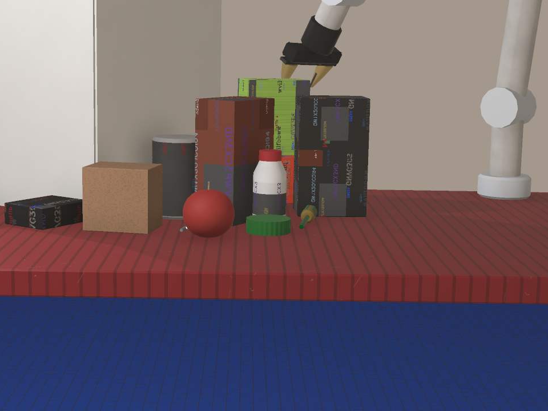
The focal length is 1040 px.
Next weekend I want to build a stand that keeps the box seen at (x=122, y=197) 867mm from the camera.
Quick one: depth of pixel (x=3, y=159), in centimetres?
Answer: roughly 147.7 centimetres
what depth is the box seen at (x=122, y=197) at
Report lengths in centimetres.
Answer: roughly 130 centimetres
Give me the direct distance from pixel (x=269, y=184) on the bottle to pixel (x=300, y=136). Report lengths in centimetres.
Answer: roughly 11 centimetres
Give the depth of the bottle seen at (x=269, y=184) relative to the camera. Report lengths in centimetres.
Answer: roughly 135.8 centimetres
